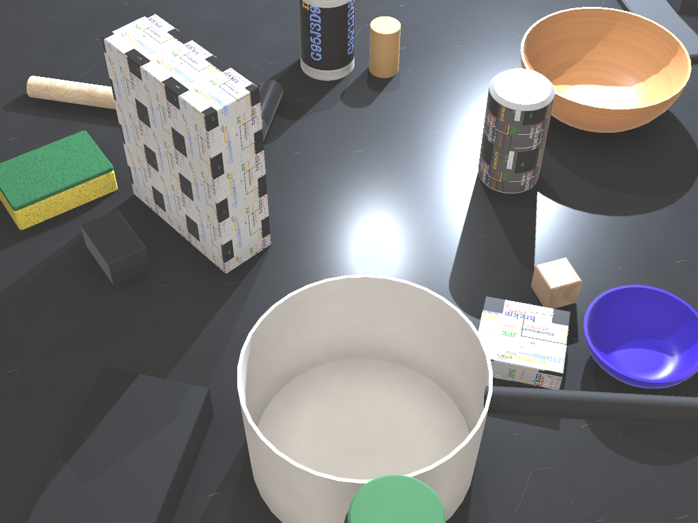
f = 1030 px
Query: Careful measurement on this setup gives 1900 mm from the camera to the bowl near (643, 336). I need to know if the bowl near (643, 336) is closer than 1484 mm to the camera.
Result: no
